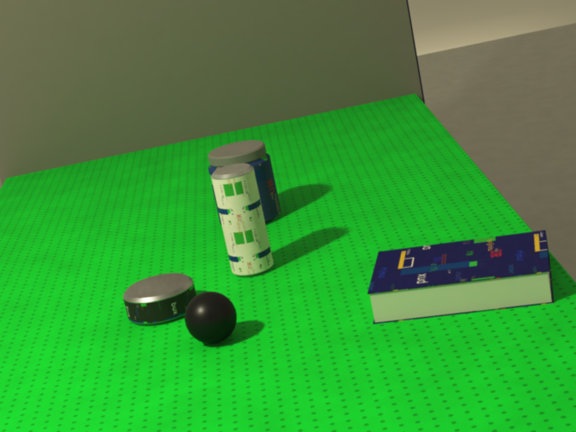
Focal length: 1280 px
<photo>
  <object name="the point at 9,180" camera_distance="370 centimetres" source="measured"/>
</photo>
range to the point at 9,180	370 centimetres
